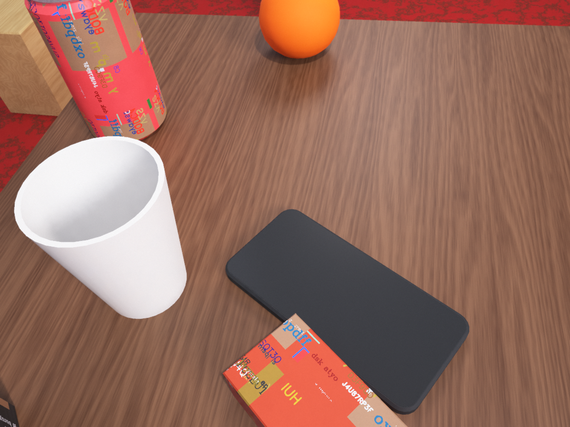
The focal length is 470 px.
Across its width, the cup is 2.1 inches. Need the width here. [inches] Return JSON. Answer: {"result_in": 2.1}
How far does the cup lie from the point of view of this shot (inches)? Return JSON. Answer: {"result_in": 8.4}
